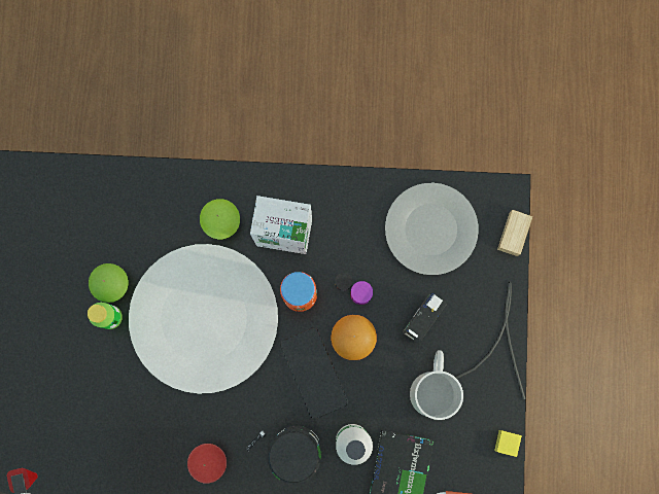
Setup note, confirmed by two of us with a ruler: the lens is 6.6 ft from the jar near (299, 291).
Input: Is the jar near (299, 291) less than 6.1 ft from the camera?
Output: no
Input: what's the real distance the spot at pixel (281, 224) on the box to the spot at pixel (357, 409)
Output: I get 1.4 ft.
